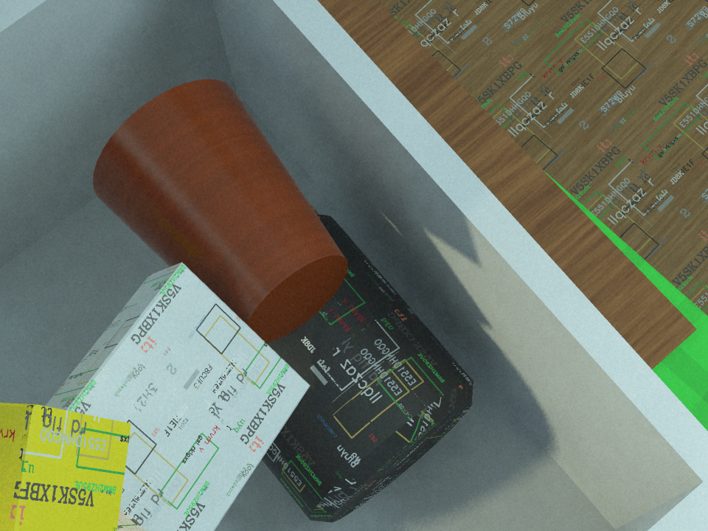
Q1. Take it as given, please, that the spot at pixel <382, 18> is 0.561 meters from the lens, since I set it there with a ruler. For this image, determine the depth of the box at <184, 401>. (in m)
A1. 0.379 meters.

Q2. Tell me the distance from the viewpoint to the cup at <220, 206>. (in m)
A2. 0.399 meters.

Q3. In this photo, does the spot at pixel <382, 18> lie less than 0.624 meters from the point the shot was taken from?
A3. Yes.

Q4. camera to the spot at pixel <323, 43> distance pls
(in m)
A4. 0.395 meters.

